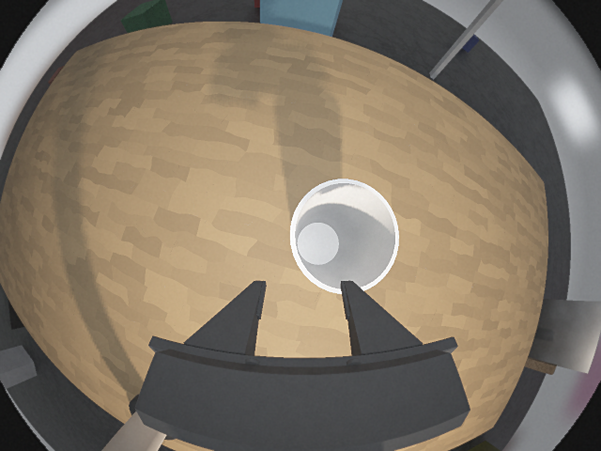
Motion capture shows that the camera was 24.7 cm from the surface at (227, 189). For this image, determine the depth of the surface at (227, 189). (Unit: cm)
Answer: 24.7 cm.
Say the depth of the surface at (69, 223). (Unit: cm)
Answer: 20.6 cm.
